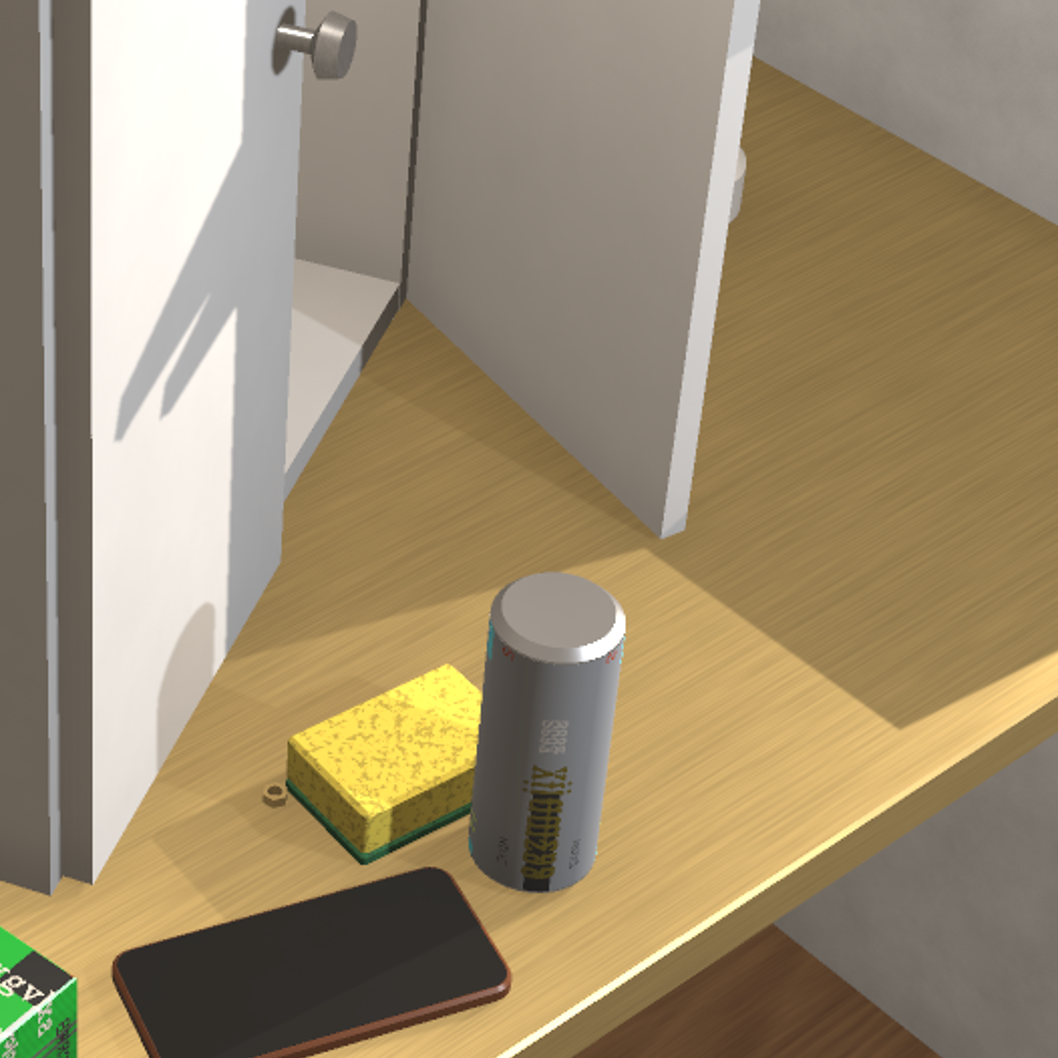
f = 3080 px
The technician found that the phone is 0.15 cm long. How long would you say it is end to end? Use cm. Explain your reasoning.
0.15 cm can't be right, so I'll go by the picture.
Distance ~ 121.5 cm
Edge pixels: (135, 1027), (482, 925)
Apparent size = sqrt((482 - 135)**2 + (1027 - 925)**2) = 362 px
Real size = distance * apparent size / focal length = 121.5 * 362 / 3080 = 14.3 cm
